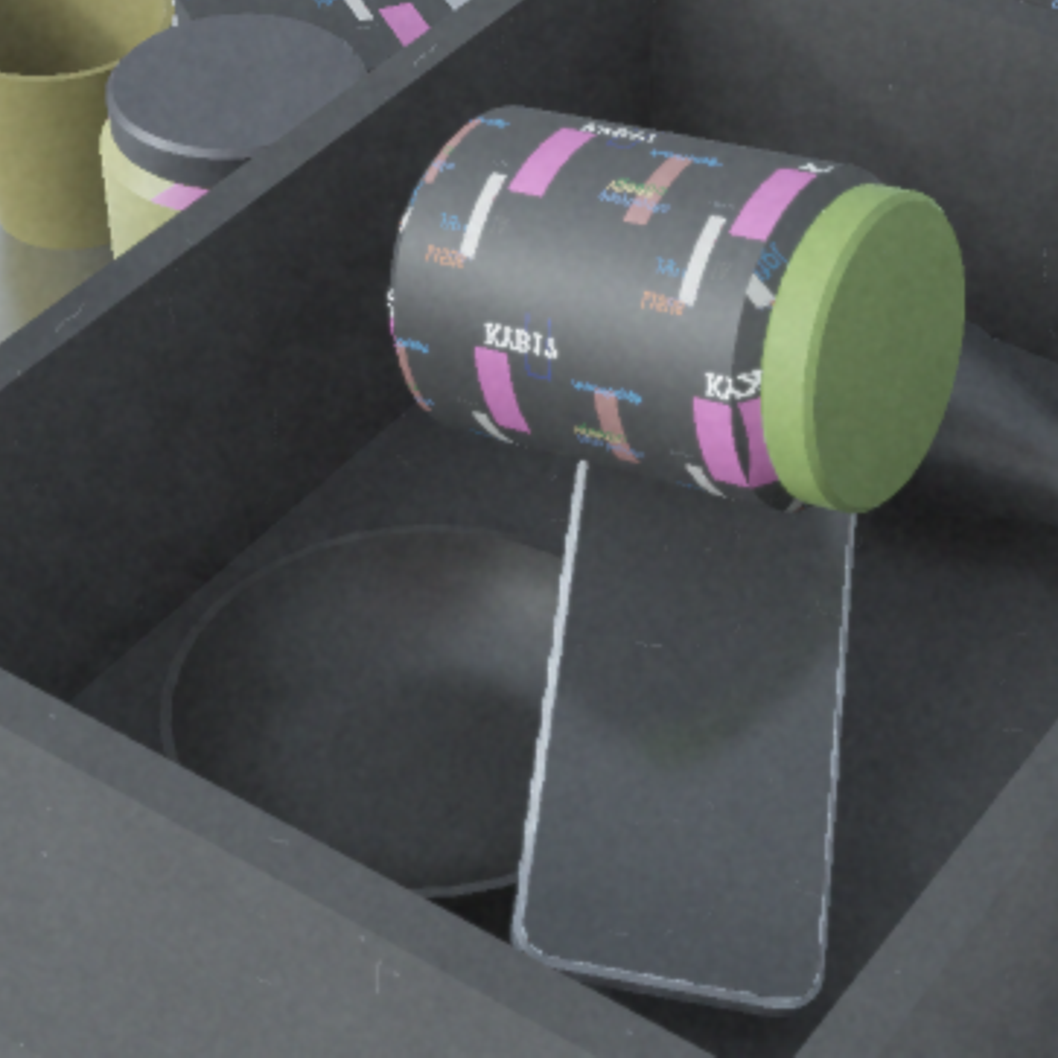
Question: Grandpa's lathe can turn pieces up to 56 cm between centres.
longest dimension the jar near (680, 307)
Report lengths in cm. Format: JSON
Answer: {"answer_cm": 14.8}

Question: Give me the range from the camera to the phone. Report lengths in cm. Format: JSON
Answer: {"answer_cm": 74.9}

